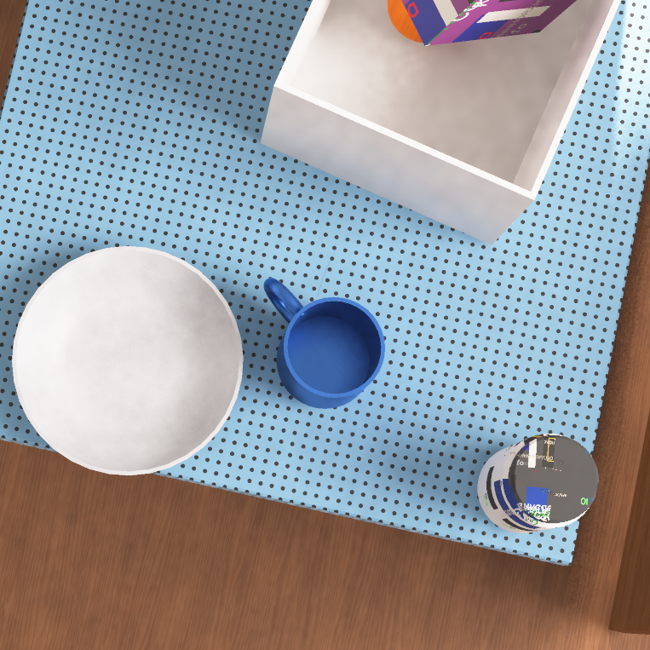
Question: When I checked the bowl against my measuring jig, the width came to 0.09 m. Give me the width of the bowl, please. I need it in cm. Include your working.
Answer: Physical size = 9.0 cm (your figure)
So the width is 9.0 cm.
